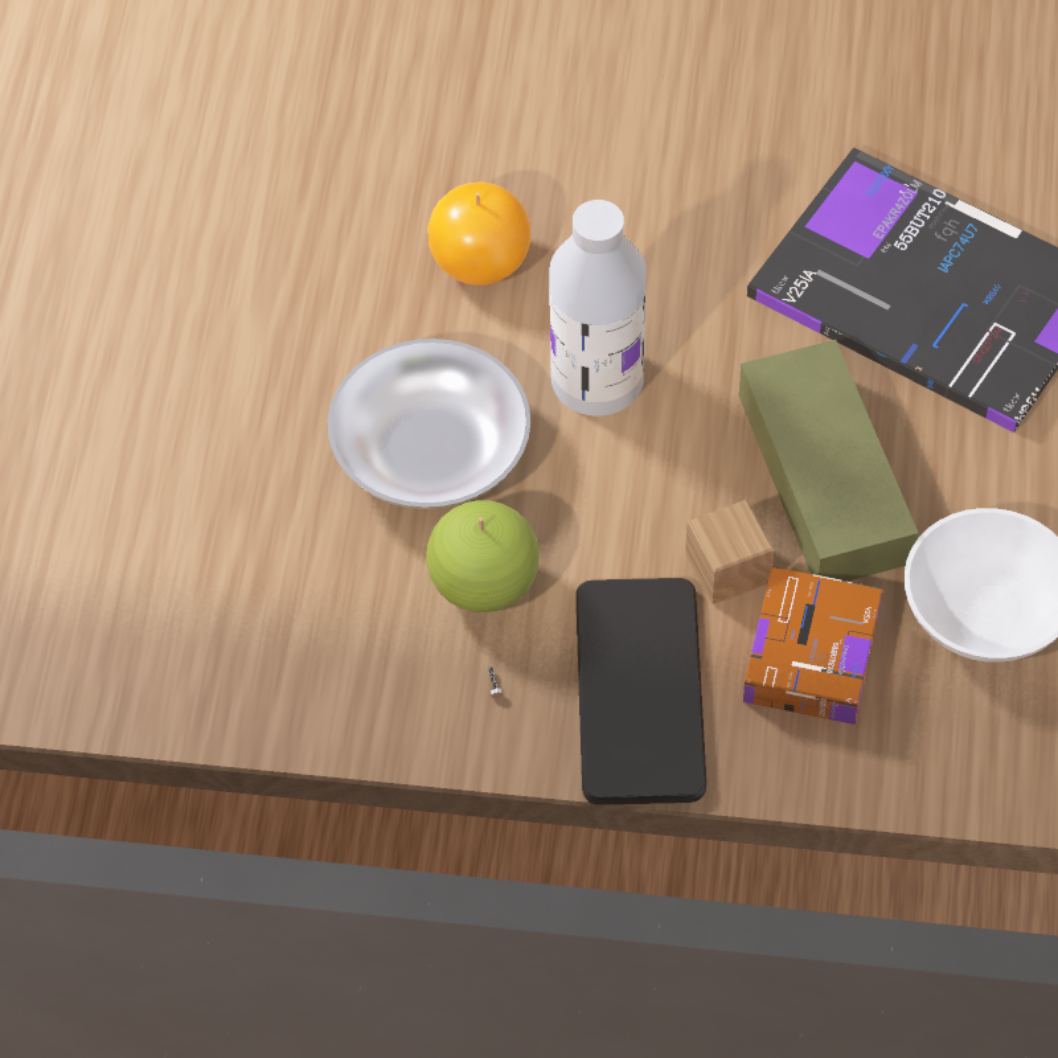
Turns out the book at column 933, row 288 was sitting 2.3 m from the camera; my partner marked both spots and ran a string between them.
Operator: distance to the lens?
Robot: 2.3 m
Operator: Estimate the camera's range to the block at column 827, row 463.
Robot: Around 2.2 m
